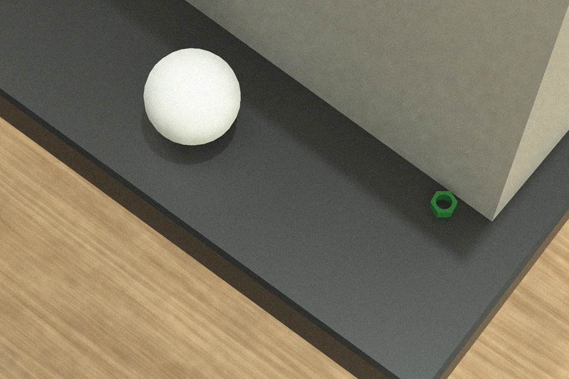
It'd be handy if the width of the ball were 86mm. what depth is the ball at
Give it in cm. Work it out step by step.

Actual size ≈ 3.9 cm
Edges: (144, 103), (239, 89)
Size in pixels = sqrt((239 - 144)^2 + (103 - 89)^2) = 96 px
Focal length ≈ 1540 px
Distance = focal length * actual size / size in pixels = 1540 * 3.9 / 96 = 62.6 cm
